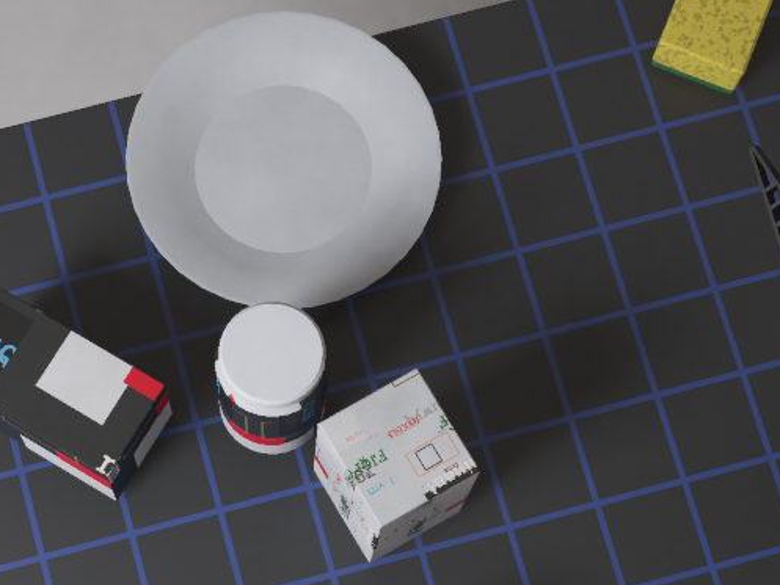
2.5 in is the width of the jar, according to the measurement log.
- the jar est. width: 2.5 in.
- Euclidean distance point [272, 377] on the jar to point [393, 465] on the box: 3.4 in.
